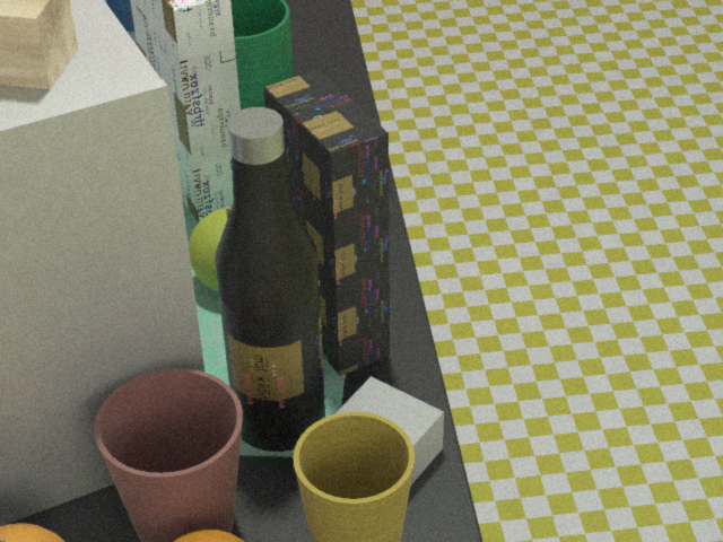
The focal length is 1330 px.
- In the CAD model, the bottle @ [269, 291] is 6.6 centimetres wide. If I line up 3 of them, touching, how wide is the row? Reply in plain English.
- It works out to 19.8 centimetres.
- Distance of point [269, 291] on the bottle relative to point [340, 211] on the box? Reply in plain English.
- Straight line: 9 centimetres.
